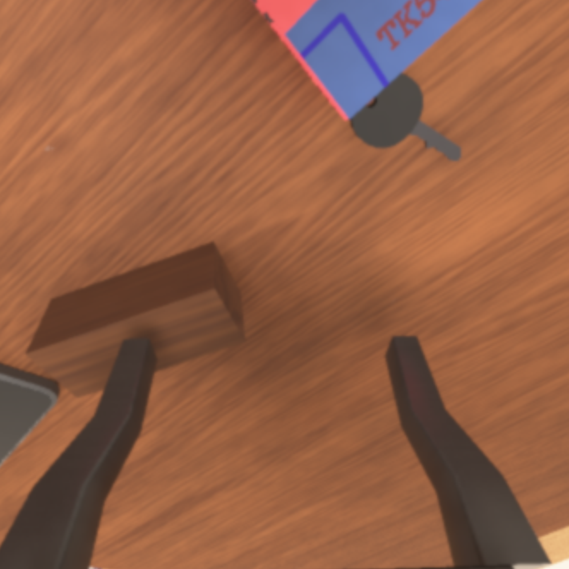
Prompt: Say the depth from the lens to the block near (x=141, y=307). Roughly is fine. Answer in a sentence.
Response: The camera is 14cm from the block near (x=141, y=307).

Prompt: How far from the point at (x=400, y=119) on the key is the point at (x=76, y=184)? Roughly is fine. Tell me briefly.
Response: Around 11cm, point to point.

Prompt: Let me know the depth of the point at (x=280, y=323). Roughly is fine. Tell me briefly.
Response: Somewhere near 19cm.

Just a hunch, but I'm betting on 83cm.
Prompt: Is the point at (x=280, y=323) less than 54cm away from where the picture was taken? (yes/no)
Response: yes

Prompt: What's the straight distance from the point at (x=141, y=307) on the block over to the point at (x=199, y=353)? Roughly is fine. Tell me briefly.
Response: 3cm or so.

